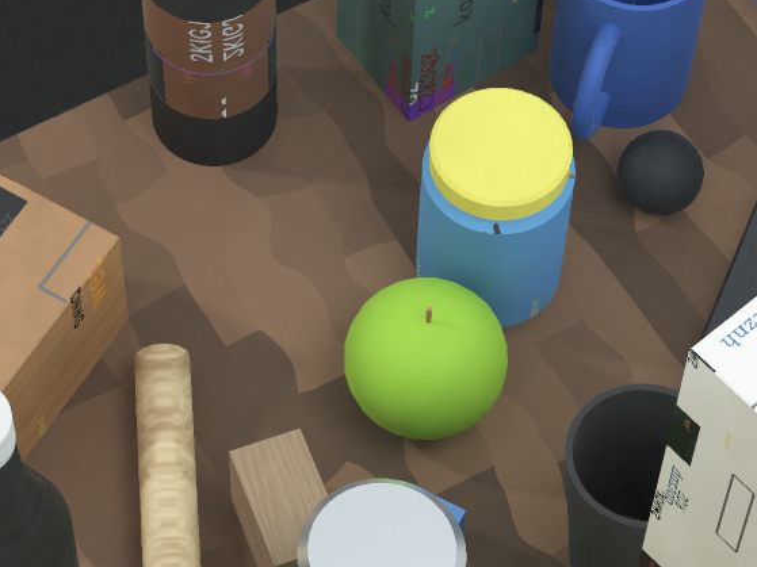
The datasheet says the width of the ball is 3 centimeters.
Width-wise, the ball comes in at 3 centimeters.
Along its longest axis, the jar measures 7 centimeters.
